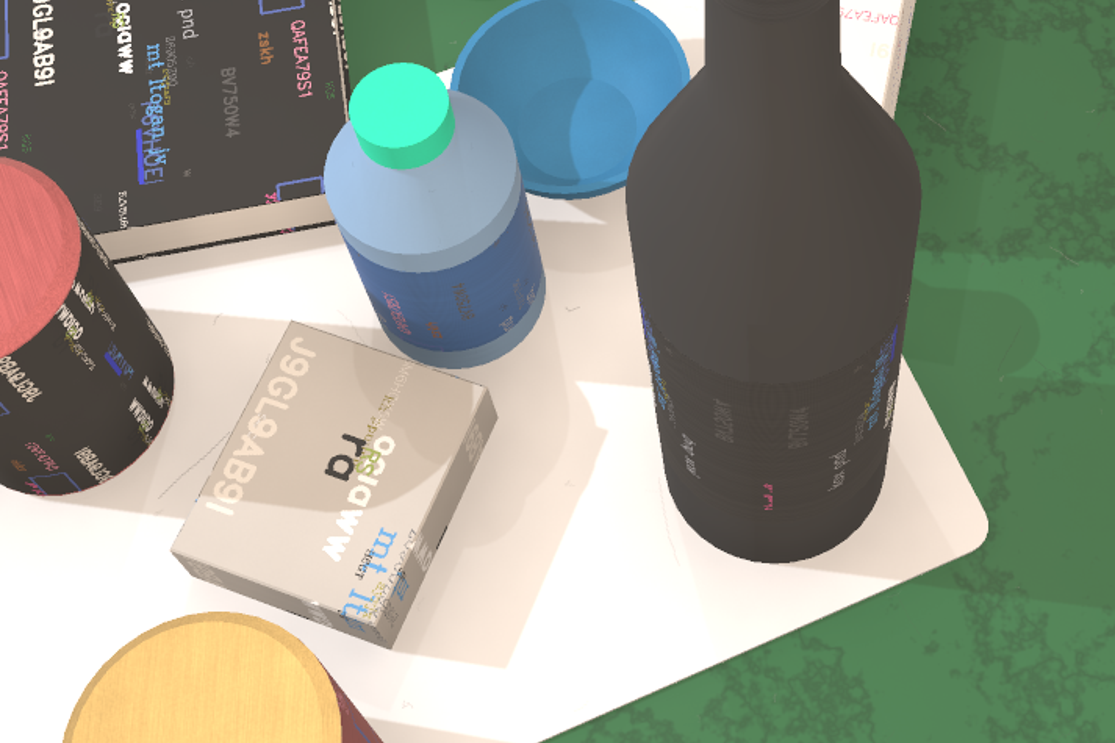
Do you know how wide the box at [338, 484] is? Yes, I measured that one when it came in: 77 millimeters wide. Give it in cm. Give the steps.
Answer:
Real size ≈ 7.7 cm, as given
Answer: 7.7 cm
